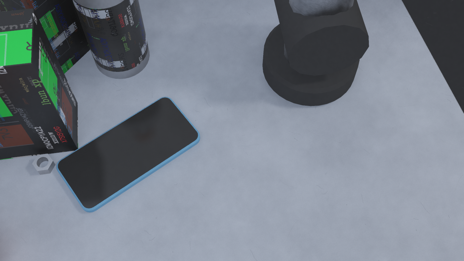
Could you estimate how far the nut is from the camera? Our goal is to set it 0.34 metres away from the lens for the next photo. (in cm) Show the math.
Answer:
Actual size ≈ 1.9 cm
Edge pixels: (36, 169), (51, 158)
Size in pixels = √((51 − 36)² + (169 − 158)²) = 19 px
Focal length ≈ 570 px
Depth = focal length × actual size / size in pixels = 570 × 1.9 / 19 = 57.0 cm
